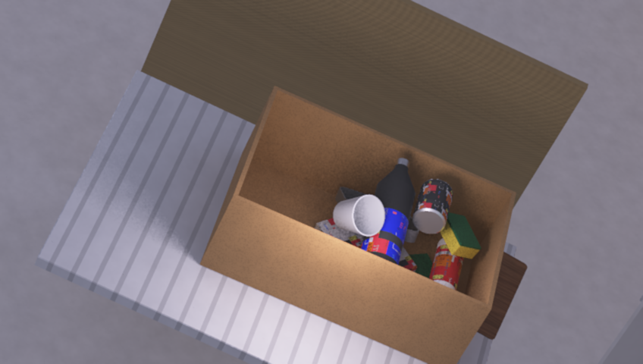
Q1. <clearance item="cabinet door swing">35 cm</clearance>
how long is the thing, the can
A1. 12 cm

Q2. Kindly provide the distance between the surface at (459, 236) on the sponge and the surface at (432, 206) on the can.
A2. 11 cm

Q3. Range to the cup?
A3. 466 cm

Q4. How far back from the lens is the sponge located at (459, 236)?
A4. 475 cm

